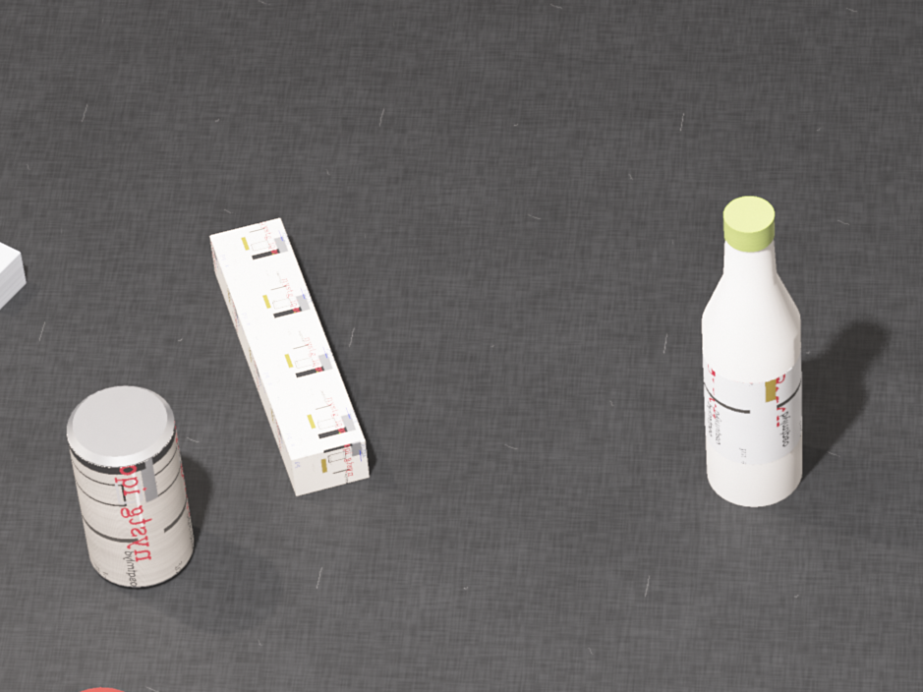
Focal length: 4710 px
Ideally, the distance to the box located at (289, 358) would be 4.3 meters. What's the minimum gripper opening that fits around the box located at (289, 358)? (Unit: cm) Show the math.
Distance ~ 301.4 cm
Opposite edges: (250, 370), (326, 343)
Size in the image = sqrt((326 - 250)**2 + (370 - 343)**2) = 81 px
Real size = distance * size in the image / focal length = 301.4 * 81 / 4710 = 5.2 cm
